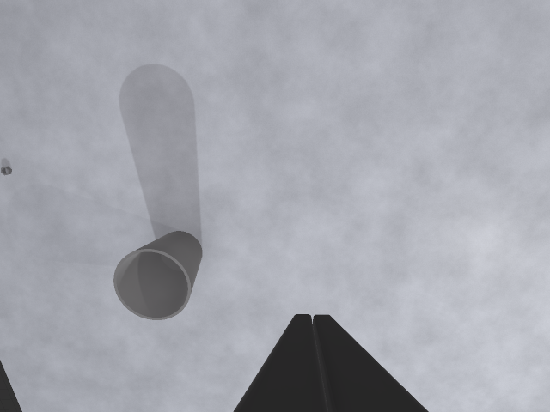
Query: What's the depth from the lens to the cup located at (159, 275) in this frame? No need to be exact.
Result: 40 centimetres
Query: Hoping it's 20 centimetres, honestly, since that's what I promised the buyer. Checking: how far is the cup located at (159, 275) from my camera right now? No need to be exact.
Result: 40 centimetres
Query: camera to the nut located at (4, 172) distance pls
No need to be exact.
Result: 41 centimetres
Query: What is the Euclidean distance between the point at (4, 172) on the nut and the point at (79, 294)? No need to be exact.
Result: 18 centimetres
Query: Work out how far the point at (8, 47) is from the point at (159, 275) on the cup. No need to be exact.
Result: 30 centimetres
